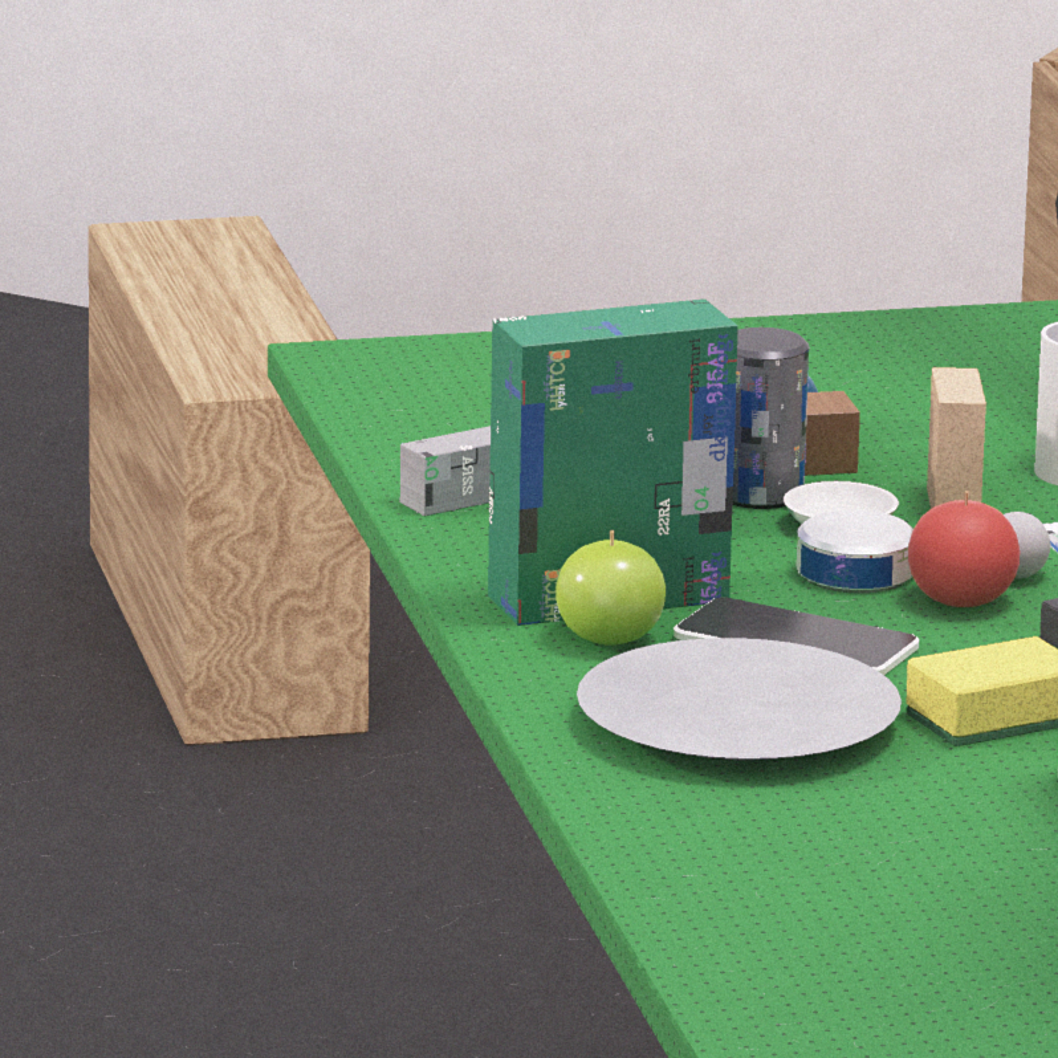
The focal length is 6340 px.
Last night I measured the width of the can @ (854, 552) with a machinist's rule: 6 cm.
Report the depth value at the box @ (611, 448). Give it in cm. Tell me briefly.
Measured from the camera, the box @ (611, 448) is 337 cm away.
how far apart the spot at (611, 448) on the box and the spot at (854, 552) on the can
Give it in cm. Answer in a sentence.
A straight line from the spot at (611, 448) on the box to the spot at (854, 552) on the can would be 16 cm long.
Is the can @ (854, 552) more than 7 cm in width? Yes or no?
no
